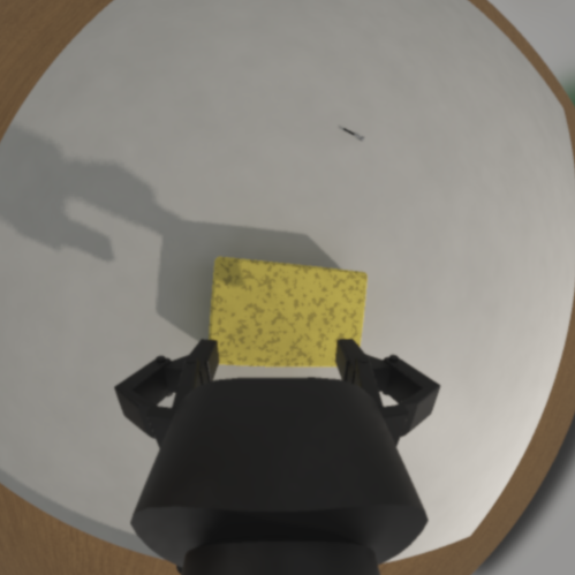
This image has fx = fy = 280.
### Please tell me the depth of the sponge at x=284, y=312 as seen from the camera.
About 7.4 inches.

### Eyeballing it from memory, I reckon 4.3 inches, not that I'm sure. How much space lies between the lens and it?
About 7.4 inches.

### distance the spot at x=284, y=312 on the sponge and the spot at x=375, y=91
About 10.1 inches.

